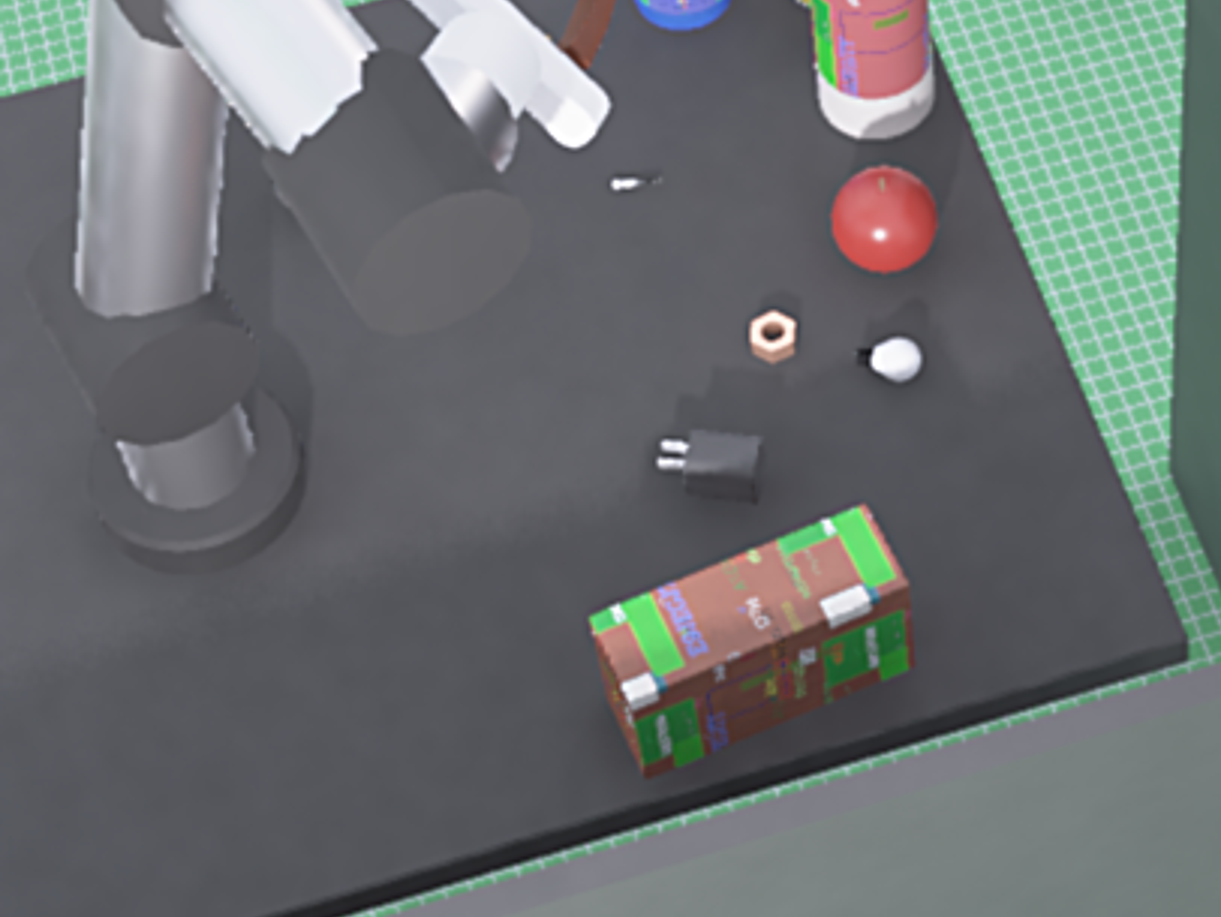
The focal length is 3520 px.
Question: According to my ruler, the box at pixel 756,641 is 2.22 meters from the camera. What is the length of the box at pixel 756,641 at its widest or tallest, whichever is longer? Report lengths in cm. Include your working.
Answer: Depth ~ 222.0 cm (as stated)
Edge pixels: (612, 701), (903, 578)
Span in pixels = sqrt((903 - 612)**2 + (701 - 578)**2) = 316 px
Real span = depth * span in pixels / focal length = 222.0 * 316 / 3520 = 19.9 cm
